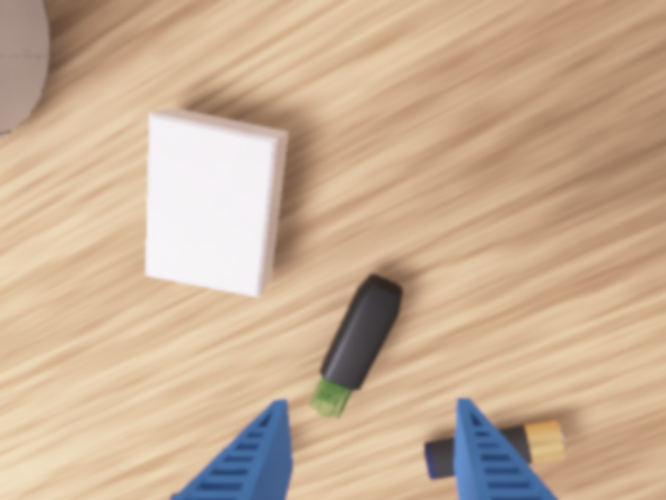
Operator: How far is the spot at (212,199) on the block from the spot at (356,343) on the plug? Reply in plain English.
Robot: My estimate is 6 cm.
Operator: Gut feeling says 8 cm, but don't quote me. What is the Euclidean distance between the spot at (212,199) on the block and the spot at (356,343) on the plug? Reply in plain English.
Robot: It's about 6 cm.
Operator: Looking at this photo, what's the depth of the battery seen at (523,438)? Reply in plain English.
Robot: Approximately 20 cm.
